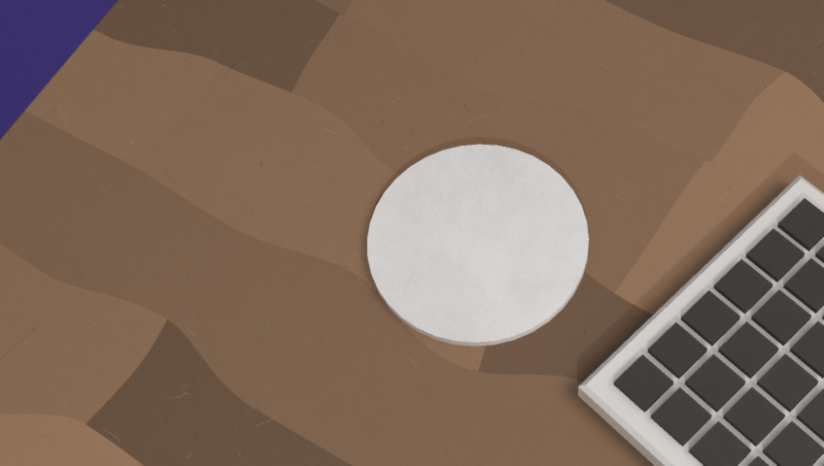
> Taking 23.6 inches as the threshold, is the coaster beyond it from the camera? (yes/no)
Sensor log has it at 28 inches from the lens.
Yes
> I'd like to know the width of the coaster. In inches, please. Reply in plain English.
4.6 inches
